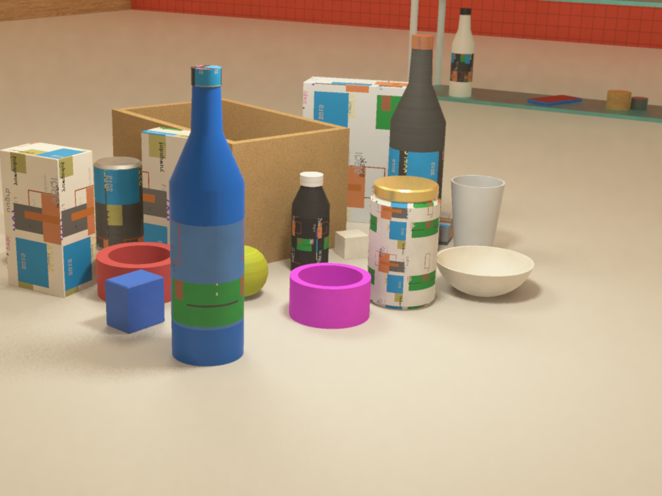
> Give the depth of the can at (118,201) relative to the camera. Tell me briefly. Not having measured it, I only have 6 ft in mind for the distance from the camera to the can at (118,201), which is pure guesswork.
The can at (118,201) is at a depth of 4.6 ft.
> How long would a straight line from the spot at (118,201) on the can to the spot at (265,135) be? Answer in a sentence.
From the spot at (118,201) on the can to the spot at (265,135) it is 0.9 ft.
